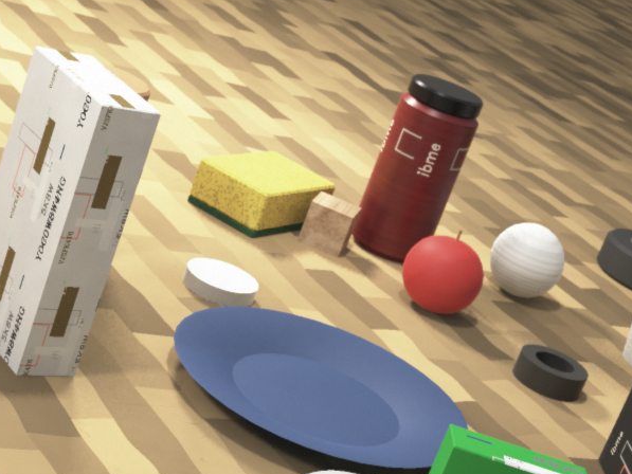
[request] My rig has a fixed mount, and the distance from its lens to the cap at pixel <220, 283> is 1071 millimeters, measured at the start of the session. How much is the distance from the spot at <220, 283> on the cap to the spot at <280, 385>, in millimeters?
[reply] About 132 millimeters.
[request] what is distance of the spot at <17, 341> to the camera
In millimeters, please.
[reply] About 861 millimeters.
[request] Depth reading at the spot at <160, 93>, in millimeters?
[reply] About 1531 millimeters.
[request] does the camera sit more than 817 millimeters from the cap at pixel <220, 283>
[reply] Yes.
